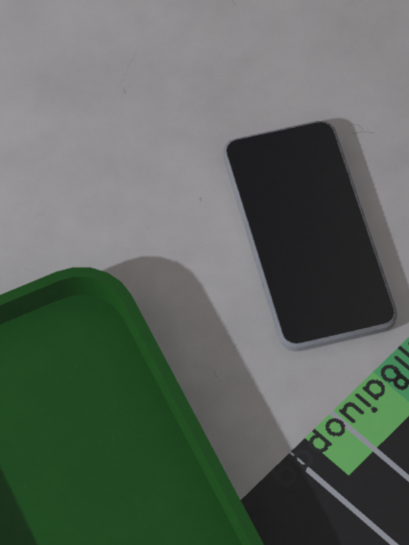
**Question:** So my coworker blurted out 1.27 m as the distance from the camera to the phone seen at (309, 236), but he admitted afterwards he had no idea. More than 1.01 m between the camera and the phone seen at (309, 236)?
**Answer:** Yep.

